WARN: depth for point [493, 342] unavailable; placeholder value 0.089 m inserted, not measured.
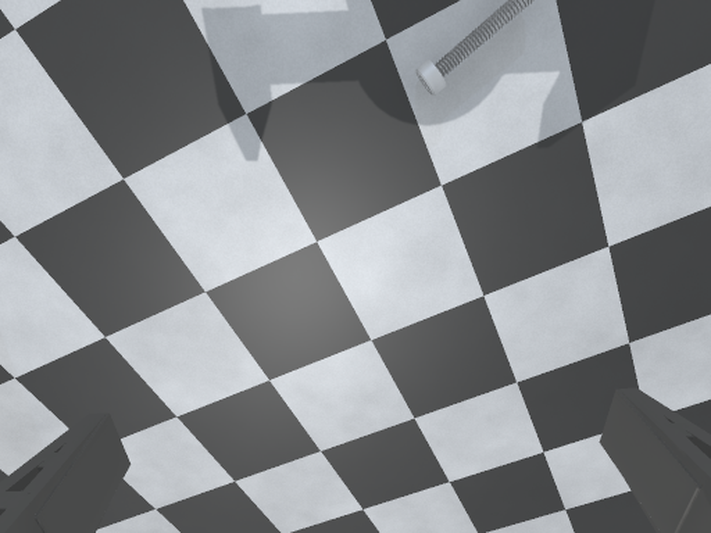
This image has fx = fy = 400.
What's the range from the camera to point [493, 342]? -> Approx. 0.201 m
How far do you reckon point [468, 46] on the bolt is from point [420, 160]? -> Approx. 0.043 m
